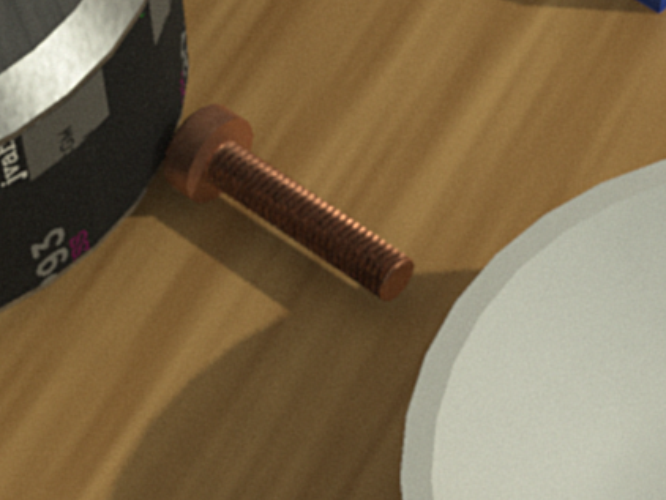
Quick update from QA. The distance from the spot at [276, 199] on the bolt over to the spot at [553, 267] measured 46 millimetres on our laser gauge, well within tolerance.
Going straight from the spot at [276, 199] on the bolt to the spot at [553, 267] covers 46 millimetres.
